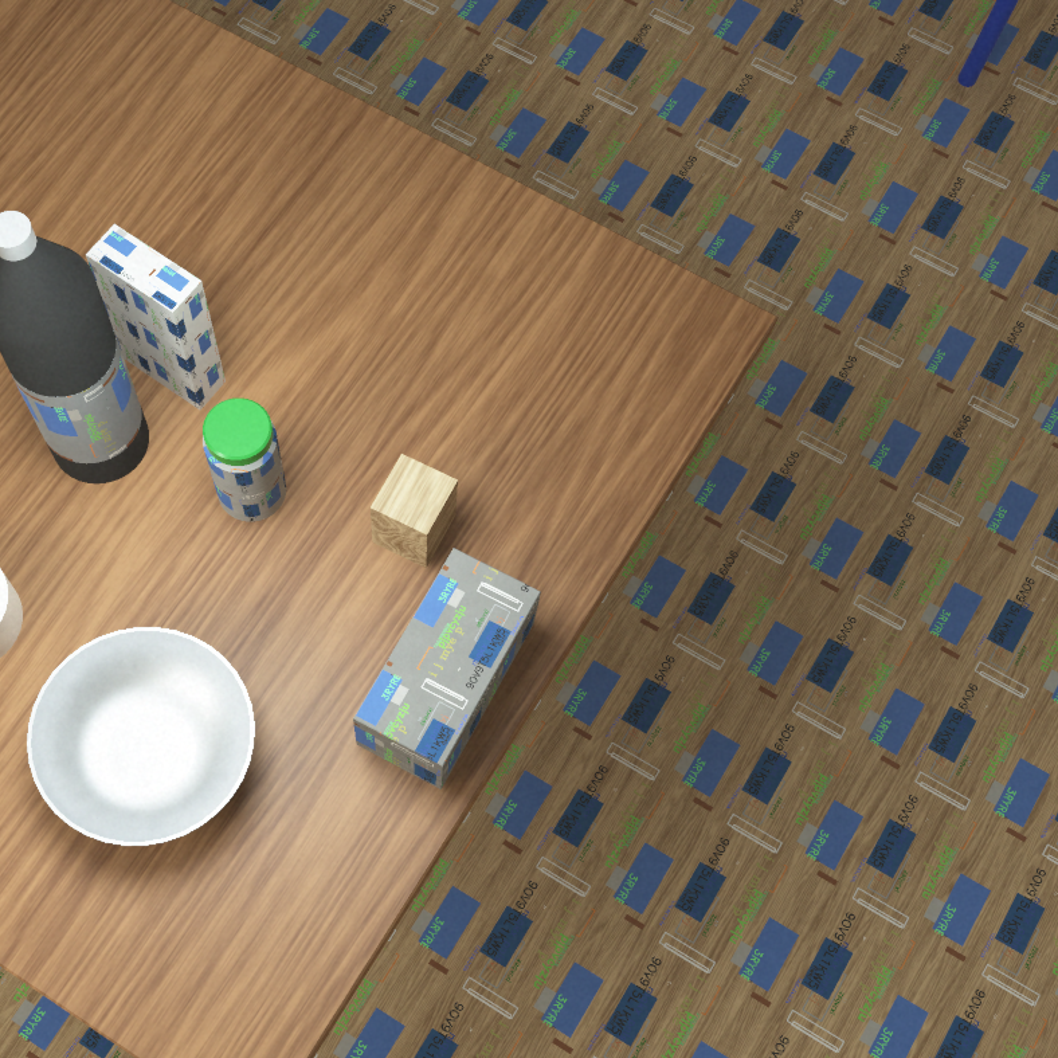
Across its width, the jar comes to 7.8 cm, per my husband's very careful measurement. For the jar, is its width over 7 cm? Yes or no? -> yes
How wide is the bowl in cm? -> 24.9 cm
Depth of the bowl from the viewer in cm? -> 167.6 cm.
